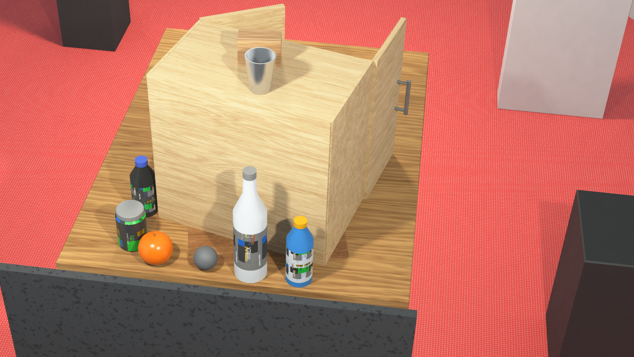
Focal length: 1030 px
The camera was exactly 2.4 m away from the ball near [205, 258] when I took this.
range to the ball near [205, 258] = 2.4 m
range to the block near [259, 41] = 2.32 m
